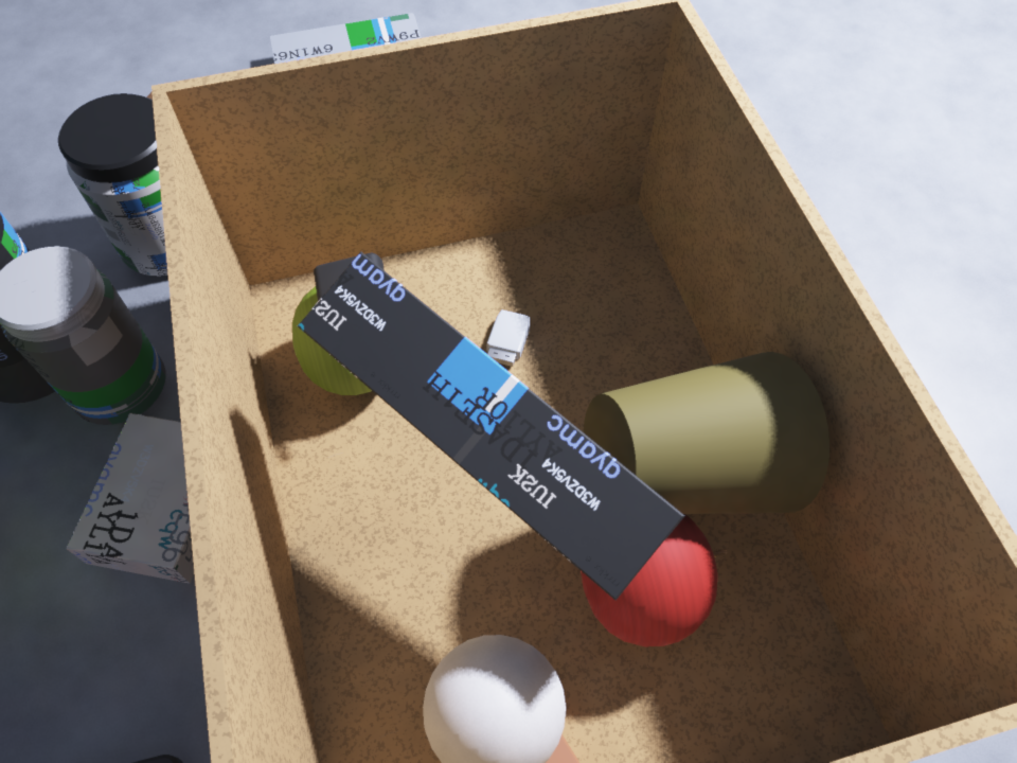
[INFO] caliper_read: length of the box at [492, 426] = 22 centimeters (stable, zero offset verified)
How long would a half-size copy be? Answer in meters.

It works out to 0.11 metres.

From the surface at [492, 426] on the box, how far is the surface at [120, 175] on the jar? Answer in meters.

0.365 metres

